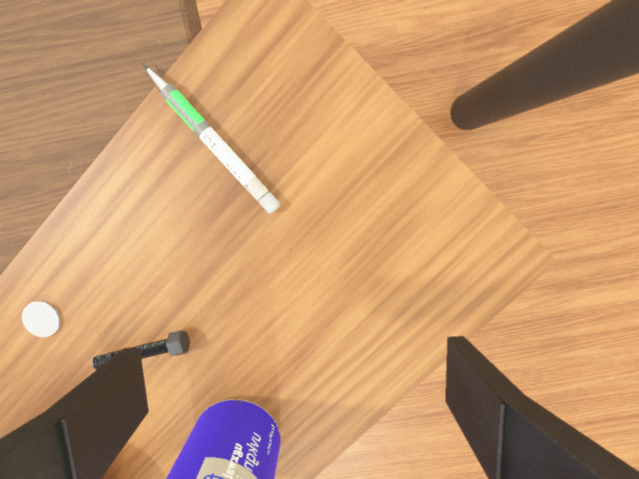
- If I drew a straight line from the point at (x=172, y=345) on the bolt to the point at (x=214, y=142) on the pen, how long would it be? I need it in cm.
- 11.3 cm
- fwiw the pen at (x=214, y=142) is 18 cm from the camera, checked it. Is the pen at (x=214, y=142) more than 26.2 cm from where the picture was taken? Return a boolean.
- false
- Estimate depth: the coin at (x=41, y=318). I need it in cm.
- 20.5 cm
